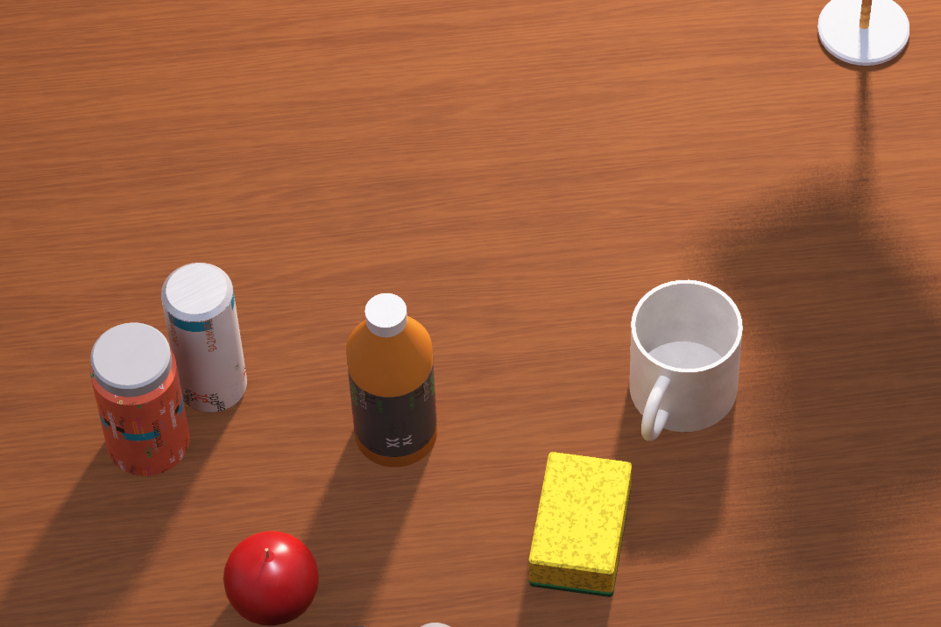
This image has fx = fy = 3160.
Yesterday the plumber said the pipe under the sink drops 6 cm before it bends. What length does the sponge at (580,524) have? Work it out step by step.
Distance ≈ 235.0 cm
Opposite edges: (568, 591), (591, 457)
Size in the image = √((591 − 568)² + (591 − 457)²) = 136 px
Real size = distance × size in the image / focal length = 235.0 × 136 / 3160 = 10.1 cm
